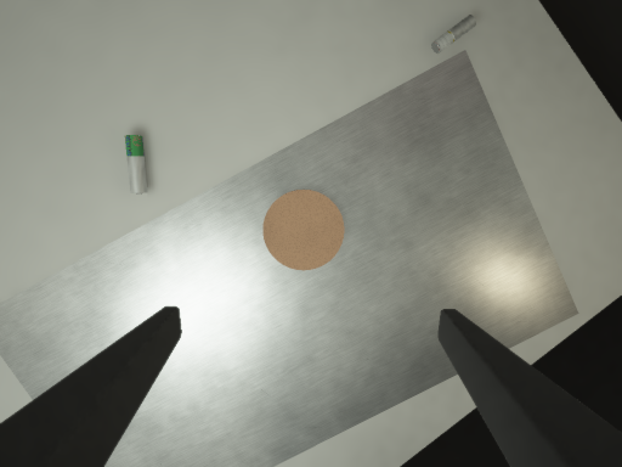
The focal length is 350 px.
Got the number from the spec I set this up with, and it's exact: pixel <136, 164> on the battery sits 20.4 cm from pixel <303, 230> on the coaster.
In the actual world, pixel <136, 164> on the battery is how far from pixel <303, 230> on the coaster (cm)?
20.4 cm.

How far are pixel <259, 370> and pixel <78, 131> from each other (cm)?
Approx. 36.1 cm.

